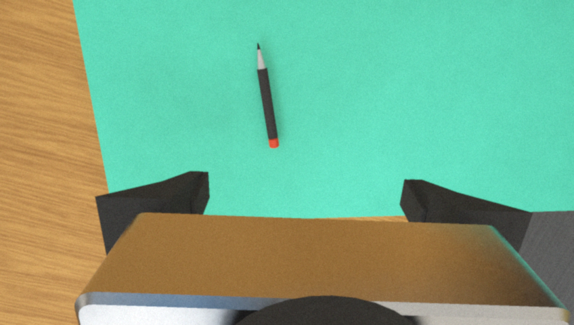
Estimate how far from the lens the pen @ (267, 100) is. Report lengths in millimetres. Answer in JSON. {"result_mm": 302}
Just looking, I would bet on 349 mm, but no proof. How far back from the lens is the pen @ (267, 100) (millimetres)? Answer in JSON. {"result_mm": 302}
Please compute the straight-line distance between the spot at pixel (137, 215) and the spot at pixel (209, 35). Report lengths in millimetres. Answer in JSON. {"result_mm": 223}
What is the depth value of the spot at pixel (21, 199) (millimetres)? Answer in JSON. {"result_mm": 336}
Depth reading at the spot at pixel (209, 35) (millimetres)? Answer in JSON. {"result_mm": 292}
